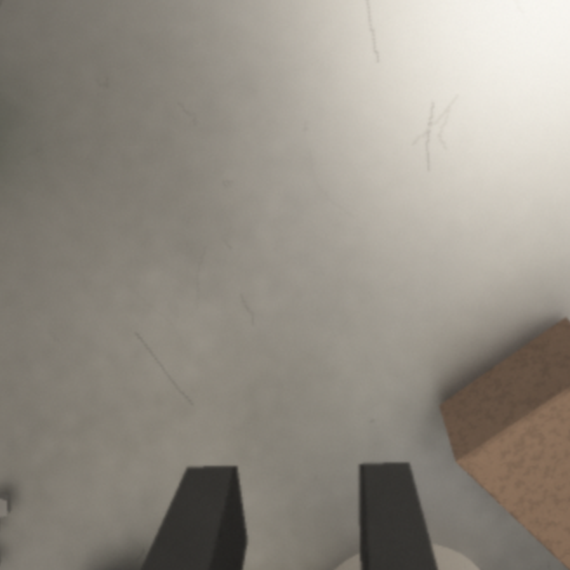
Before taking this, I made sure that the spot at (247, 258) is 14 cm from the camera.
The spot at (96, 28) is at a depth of 12 cm.
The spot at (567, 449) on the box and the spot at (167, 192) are 11 cm apart.
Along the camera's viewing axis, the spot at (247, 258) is 14 cm out.
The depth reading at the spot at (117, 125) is 13 cm.
